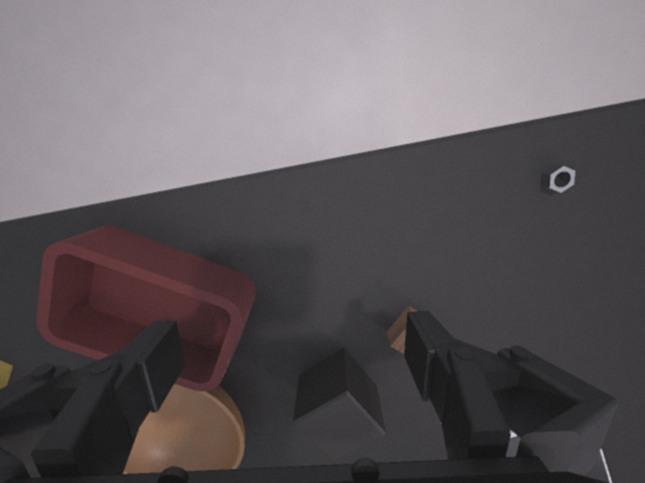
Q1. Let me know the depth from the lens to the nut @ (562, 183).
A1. 16.4 centimetres

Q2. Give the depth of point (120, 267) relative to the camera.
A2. 15.4 centimetres

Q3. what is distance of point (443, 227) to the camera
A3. 17.7 centimetres

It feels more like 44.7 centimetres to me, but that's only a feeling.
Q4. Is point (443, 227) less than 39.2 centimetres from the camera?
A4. yes

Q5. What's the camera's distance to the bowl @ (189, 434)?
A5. 23.1 centimetres

